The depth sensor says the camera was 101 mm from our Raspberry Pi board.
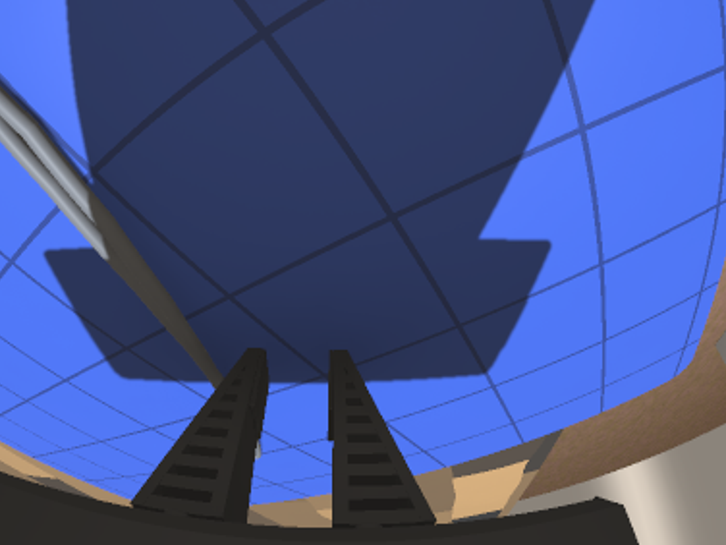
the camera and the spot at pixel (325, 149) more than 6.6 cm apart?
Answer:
yes
